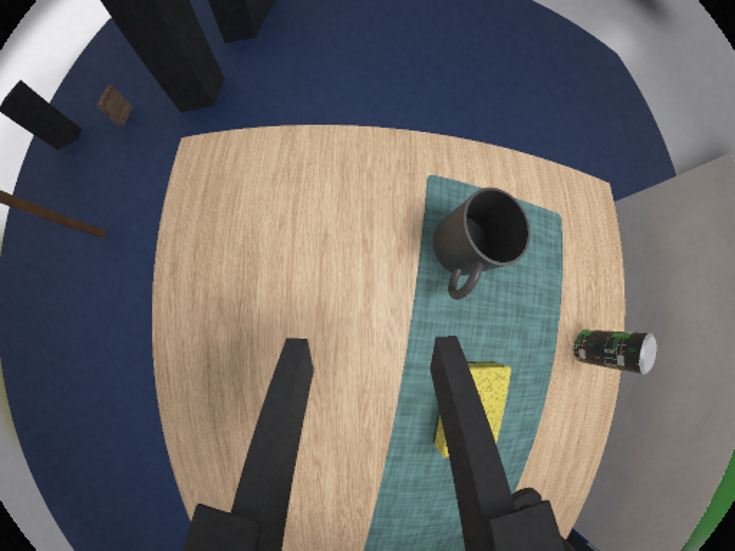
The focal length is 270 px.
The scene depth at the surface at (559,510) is 0.289 m.
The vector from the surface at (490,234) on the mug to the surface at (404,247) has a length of 0.111 m.
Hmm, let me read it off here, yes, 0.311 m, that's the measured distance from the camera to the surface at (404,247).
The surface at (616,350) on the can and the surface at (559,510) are 0.387 m apart.
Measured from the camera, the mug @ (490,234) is 0.306 m away.
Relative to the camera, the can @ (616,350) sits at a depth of 0.232 m.
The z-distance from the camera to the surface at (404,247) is 0.311 m.
